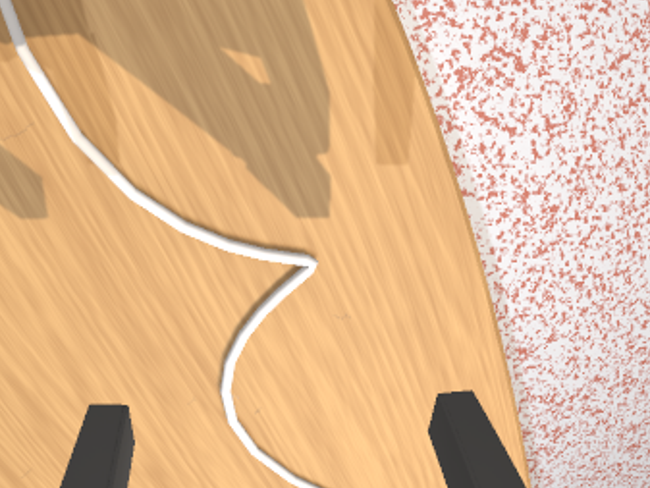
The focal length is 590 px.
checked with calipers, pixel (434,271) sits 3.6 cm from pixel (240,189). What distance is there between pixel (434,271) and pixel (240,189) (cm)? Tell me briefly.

Straight line: 3.6 cm.

